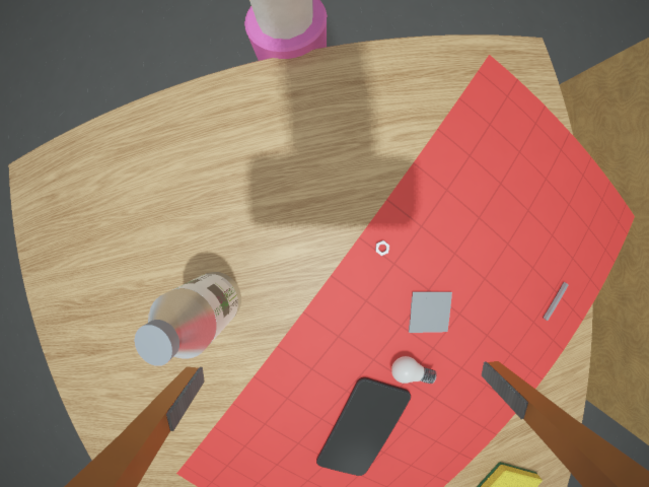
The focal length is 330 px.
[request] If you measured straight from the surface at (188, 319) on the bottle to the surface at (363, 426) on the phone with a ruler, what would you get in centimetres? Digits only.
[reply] 24.6
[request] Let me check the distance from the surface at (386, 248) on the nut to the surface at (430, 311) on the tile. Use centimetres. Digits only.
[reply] 8.6
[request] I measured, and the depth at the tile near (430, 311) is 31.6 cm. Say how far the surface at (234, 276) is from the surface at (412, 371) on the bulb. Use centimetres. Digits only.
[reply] 19.6
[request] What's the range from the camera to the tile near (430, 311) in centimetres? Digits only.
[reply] 31.6
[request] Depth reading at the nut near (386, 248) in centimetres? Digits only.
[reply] 30.9
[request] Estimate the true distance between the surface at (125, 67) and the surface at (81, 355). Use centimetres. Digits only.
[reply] 101.7
